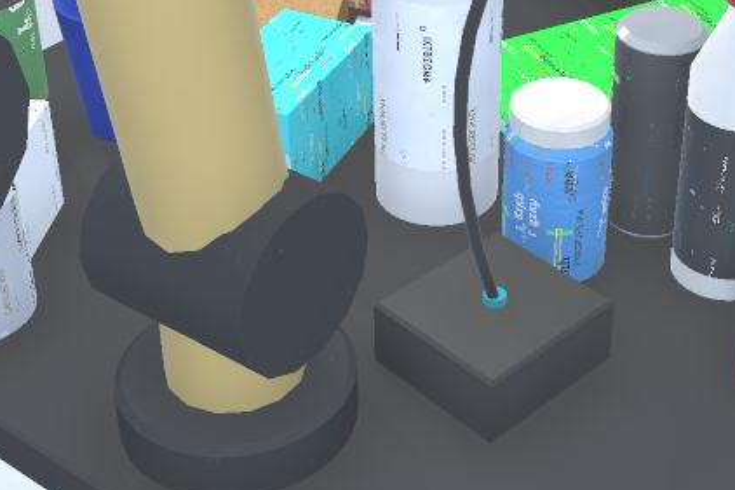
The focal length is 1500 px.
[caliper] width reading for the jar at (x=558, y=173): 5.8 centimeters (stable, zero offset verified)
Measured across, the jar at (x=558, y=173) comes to 5.8 centimeters.
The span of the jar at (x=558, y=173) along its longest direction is 10.2 centimeters.
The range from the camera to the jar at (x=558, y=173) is 80.4 centimeters.
